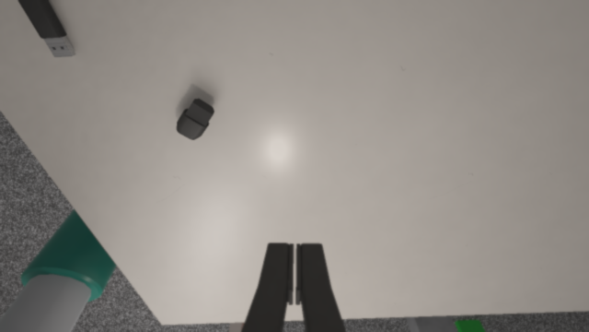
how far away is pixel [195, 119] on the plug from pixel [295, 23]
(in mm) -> They're about 100 millimeters apart.
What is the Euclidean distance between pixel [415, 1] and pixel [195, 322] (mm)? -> Approximately 543 millimeters.
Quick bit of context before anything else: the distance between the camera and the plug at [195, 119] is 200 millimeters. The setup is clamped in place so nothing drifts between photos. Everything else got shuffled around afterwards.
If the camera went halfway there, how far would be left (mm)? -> It works out to 100 millimeters.
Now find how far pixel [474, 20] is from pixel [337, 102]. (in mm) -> It comes to 103 millimeters.
